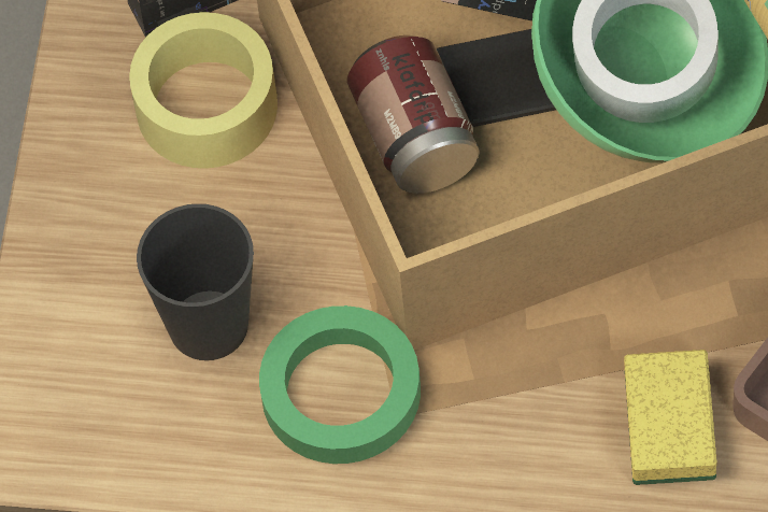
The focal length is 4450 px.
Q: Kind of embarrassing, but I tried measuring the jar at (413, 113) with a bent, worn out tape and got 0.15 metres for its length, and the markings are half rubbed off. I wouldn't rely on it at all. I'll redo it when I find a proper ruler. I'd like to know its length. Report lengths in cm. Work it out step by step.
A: Distance ≈ 318.5 cm
Opposite edges: (379, 41), (446, 185)
Span in pixels = sqrt((446 - 379)^2 + (185 - 41)^2) = 159 px
Real span = distance * span in pixels / focal length = 318.5 * 159 / 4450 = 11.4 cm
